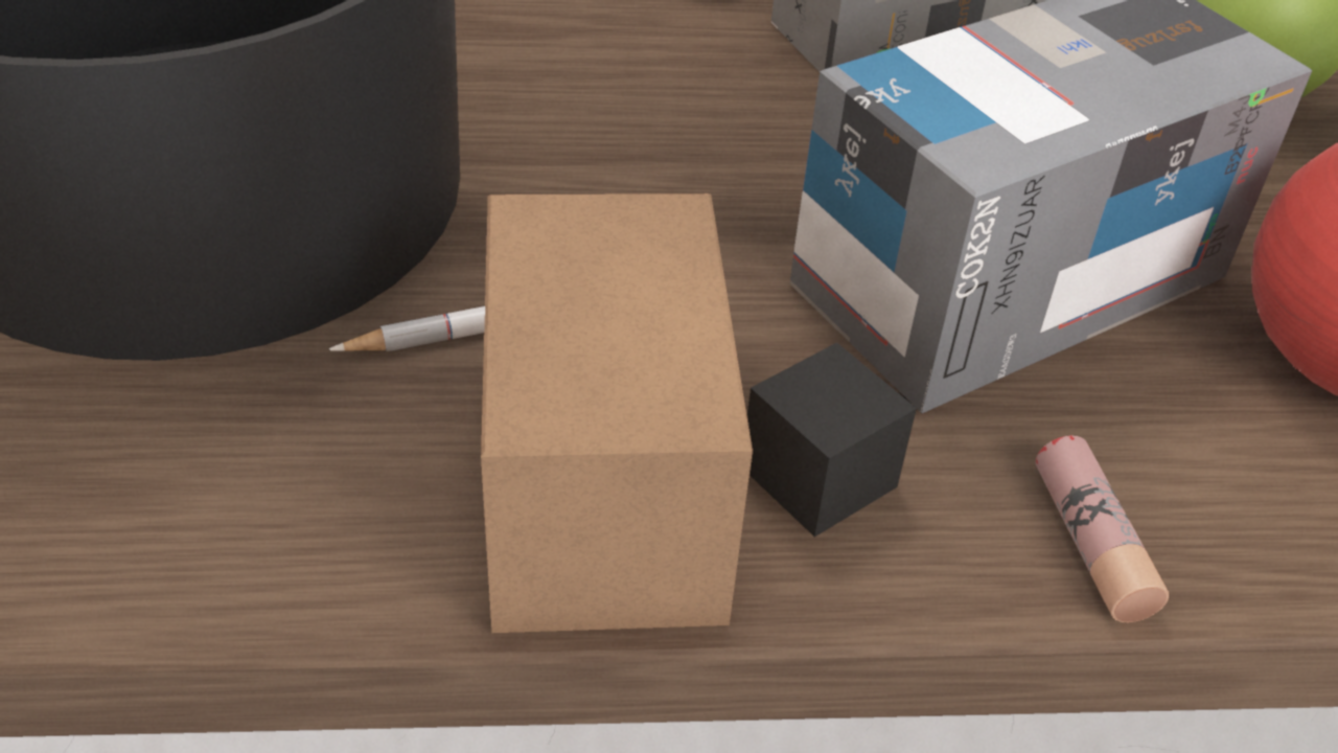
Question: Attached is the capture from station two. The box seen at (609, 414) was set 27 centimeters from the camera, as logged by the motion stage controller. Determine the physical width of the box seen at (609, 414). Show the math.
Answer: Distance = 27.0 cm, as given
Endpoints: (482, 413), (745, 412)
Size in the image = √((745 − 482)² + (413 − 412)²) = 263 px
Focal length ≈ 1410 px
True size = distance × size in the image ÷ focal length = 27.0 × 263 ÷ 1410 = 5.0 cm
